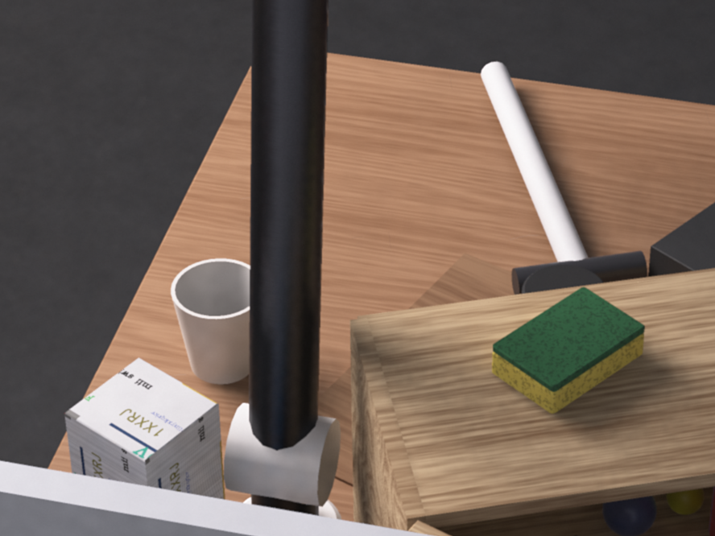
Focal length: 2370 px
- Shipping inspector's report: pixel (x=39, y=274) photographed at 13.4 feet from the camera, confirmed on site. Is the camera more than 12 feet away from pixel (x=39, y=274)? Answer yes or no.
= yes
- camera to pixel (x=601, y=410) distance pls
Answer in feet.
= 6.6
